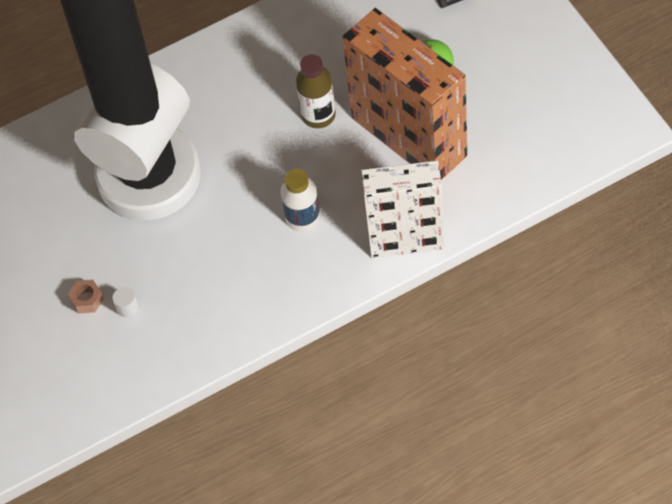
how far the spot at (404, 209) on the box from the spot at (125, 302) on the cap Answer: 1.3 ft
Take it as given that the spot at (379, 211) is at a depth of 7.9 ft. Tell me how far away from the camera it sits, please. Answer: 7.9 ft
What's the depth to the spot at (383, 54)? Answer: 8 ft
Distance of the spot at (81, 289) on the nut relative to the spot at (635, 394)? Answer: 3.5 ft
